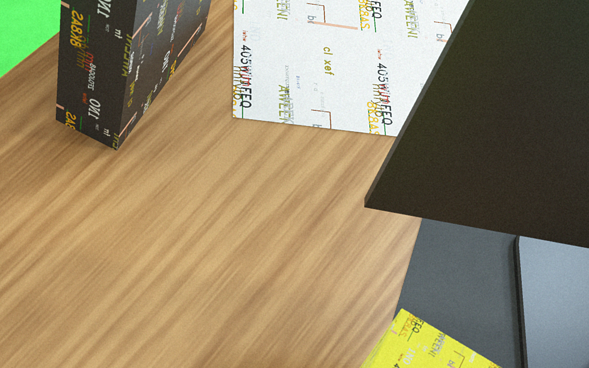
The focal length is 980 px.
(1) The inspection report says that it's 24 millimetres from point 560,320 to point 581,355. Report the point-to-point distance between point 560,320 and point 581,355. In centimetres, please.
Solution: 2.4
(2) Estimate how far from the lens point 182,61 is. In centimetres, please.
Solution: 64.8
